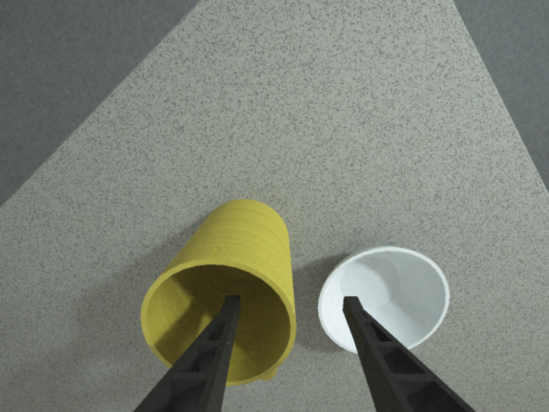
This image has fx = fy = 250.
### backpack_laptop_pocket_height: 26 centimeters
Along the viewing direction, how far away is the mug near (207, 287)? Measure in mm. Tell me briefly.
That's 214mm.

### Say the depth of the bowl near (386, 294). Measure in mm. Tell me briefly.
The bowl near (386, 294) sits about 250mm away.

